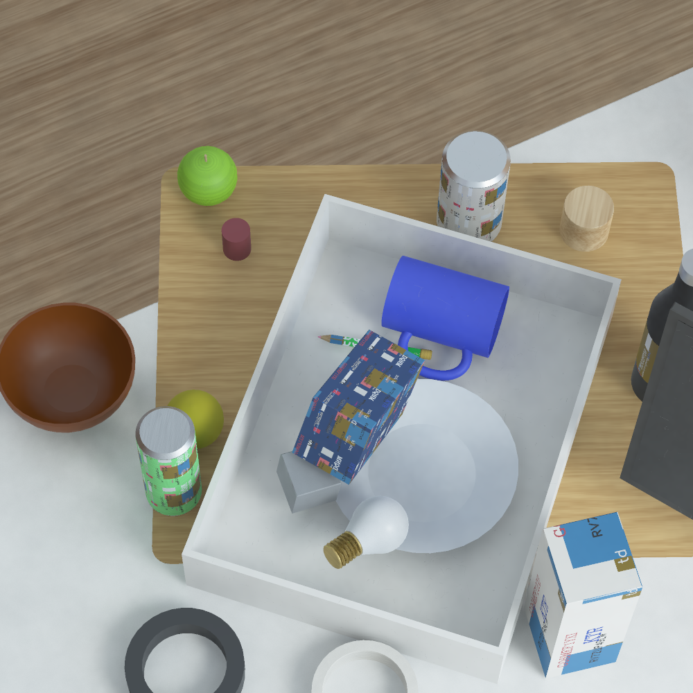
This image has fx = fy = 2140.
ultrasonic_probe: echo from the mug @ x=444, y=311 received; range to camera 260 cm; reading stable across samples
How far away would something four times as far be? Going by the figure you gave, it's 1040 cm.
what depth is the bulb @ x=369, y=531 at The range from the camera to the bulb @ x=369, y=531 is 246 cm.
